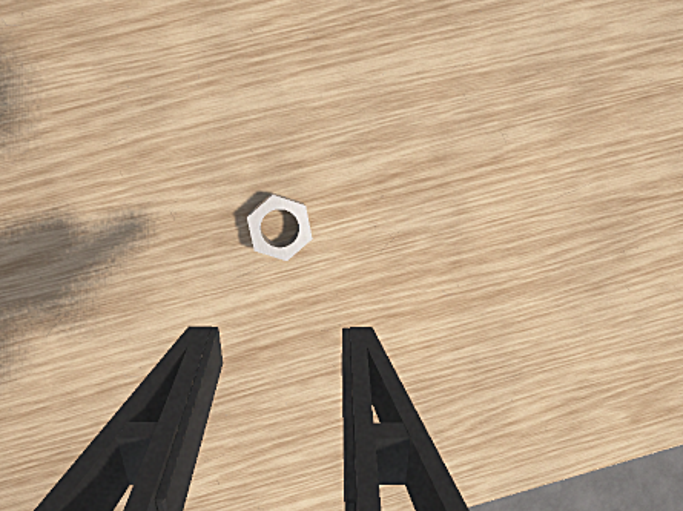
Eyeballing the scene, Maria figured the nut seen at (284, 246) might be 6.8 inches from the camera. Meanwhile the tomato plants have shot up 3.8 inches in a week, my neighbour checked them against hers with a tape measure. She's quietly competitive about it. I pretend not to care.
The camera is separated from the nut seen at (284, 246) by 9.2 inches.
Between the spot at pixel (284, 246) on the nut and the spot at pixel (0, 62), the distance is 5.4 inches.
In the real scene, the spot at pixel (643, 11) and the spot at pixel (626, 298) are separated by 5.4 inches, point to point.
